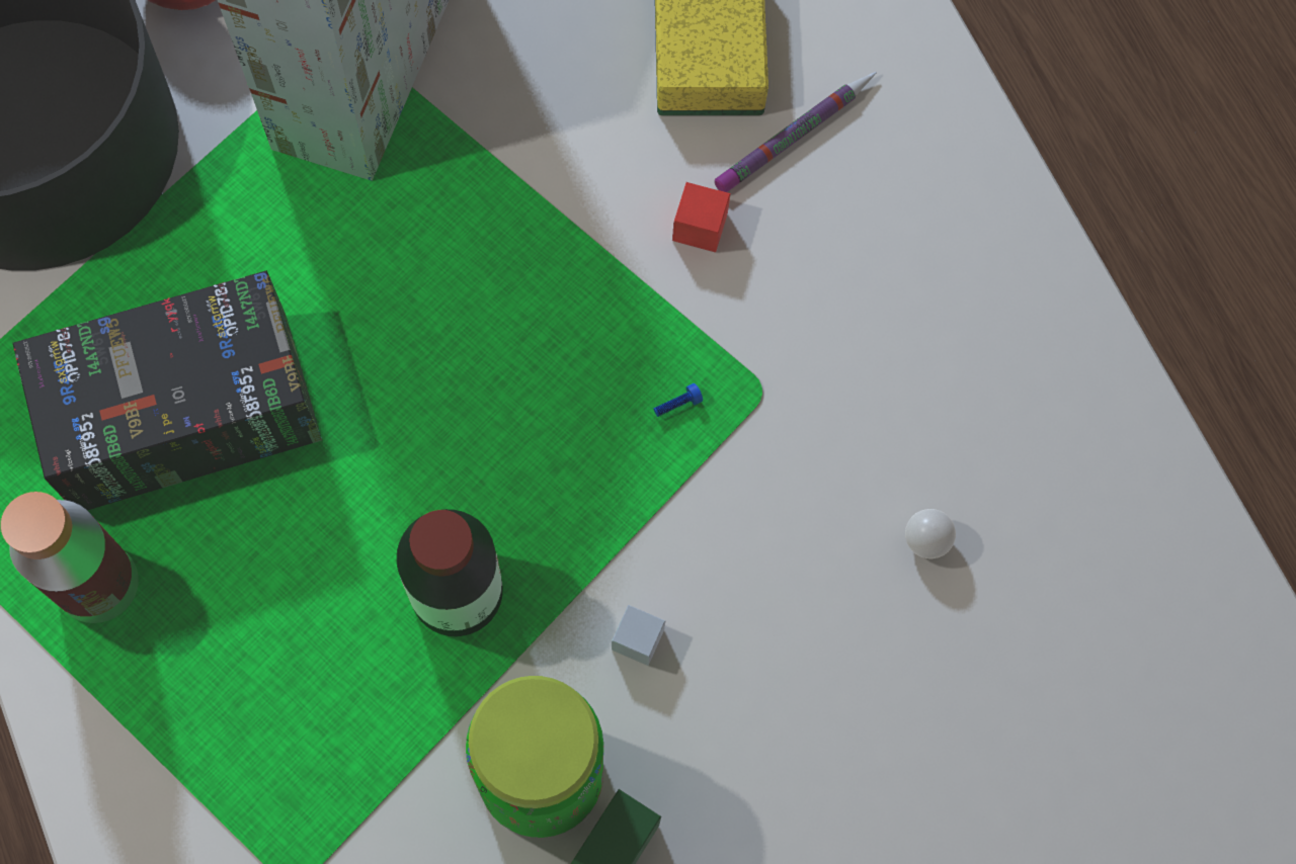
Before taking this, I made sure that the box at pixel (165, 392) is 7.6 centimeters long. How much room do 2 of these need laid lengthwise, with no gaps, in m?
Going by the figure you gave, it's 0.152 metres.

